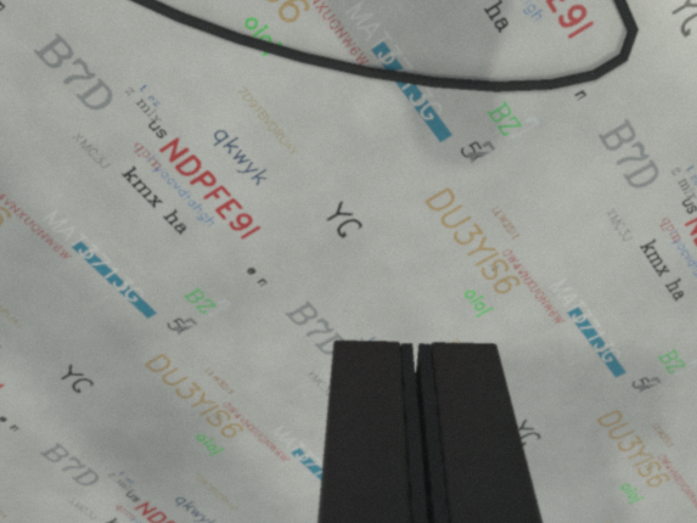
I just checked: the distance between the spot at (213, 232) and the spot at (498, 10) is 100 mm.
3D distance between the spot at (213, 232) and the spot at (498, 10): 100 mm
